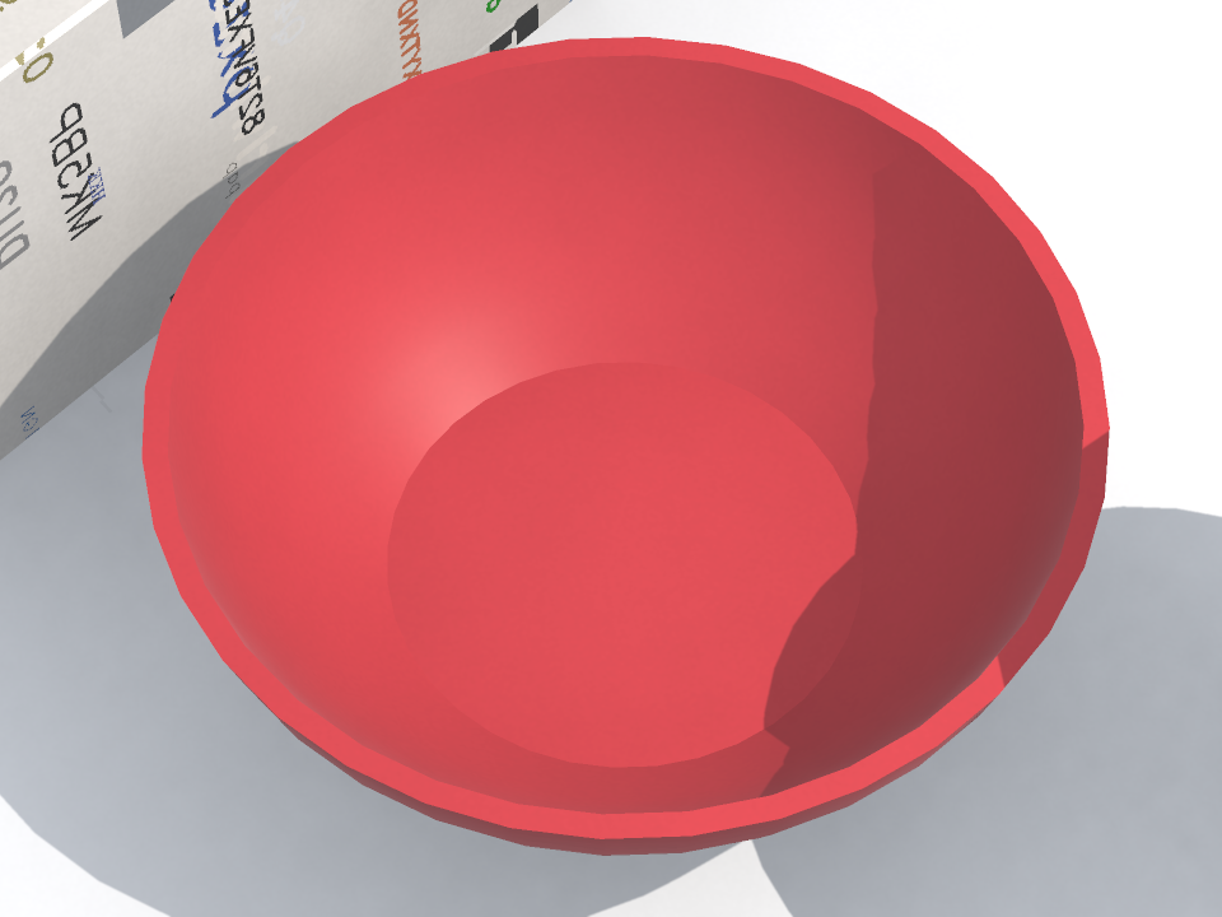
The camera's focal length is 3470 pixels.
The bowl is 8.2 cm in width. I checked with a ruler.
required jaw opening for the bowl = 8.2 cm
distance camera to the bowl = 32.4 cm
